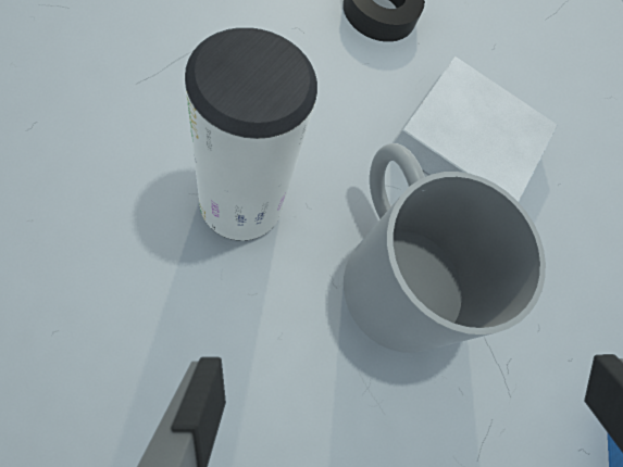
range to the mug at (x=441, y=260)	0.316 m
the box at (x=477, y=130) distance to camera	0.33 m
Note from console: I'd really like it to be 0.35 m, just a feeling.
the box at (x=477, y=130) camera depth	0.33 m
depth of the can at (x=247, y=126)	0.177 m
